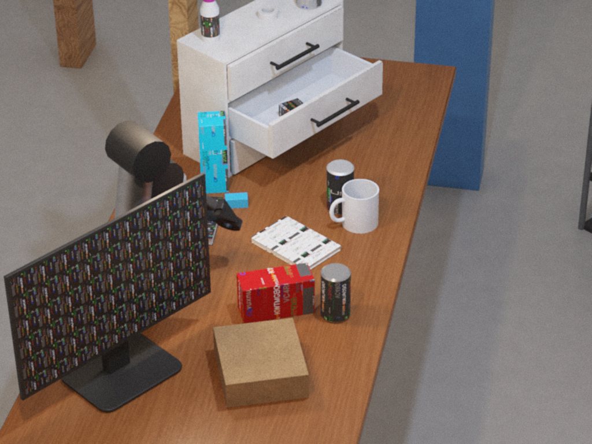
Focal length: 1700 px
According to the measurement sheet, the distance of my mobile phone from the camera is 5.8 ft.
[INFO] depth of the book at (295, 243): 13.1 ft
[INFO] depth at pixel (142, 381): 11.8 ft
